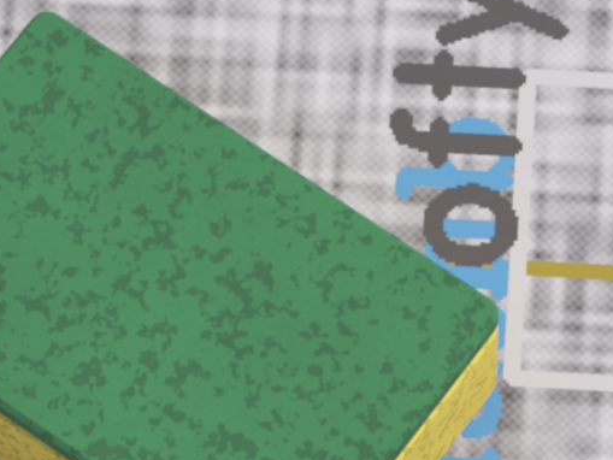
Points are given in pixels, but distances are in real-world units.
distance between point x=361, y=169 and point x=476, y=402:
56 millimeters
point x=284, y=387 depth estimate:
963 millimeters
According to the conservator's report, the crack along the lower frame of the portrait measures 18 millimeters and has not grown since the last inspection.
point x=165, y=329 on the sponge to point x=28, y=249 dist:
30 millimeters
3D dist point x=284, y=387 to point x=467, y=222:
70 millimeters
